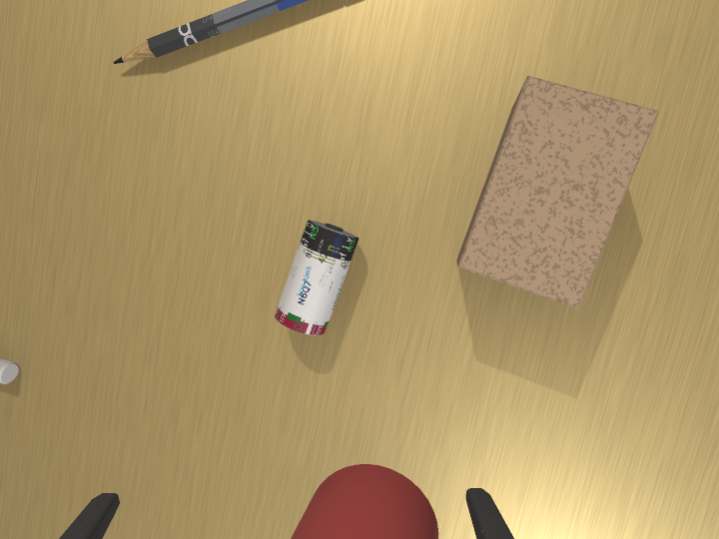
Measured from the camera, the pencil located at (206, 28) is 9 in away.
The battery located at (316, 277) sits 8.3 in from the camera.
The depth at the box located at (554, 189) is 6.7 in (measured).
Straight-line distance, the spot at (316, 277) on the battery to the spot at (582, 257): 4.4 in.
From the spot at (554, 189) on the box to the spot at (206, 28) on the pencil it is 7.2 in.
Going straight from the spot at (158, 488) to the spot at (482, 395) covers 7.6 in.
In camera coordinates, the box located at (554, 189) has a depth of 6.7 in.
